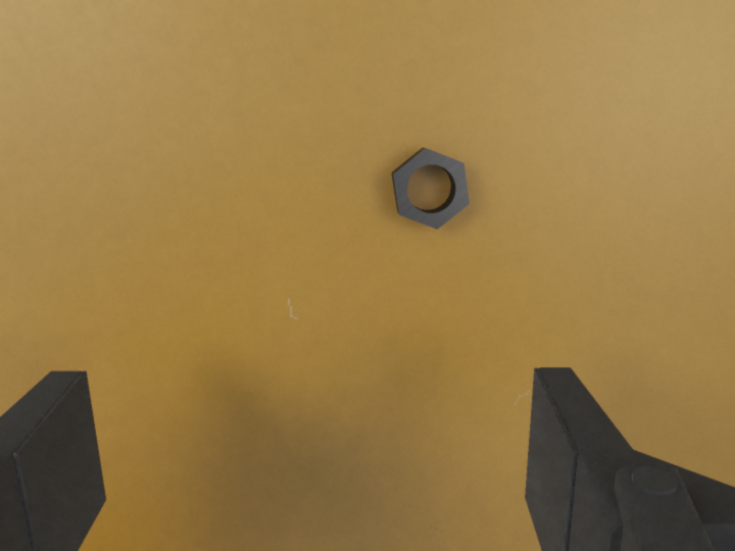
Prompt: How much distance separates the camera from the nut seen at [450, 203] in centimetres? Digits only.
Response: 13

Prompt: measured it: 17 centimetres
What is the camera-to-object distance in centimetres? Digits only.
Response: 17

